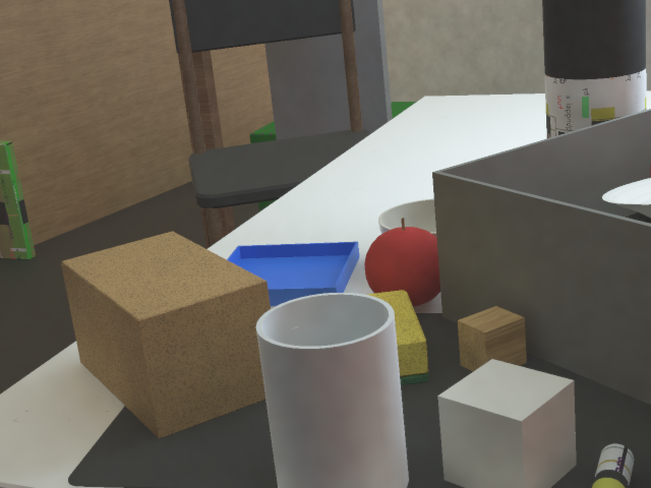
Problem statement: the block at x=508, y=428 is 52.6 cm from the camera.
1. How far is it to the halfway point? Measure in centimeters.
26.3 cm
